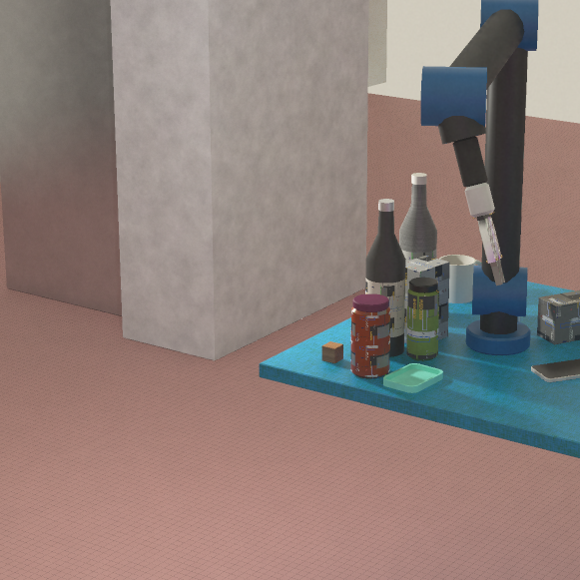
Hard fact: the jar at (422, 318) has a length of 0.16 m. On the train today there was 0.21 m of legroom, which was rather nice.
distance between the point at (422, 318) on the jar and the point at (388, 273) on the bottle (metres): 0.11
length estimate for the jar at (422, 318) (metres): 0.16
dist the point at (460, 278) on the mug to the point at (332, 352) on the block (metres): 0.44
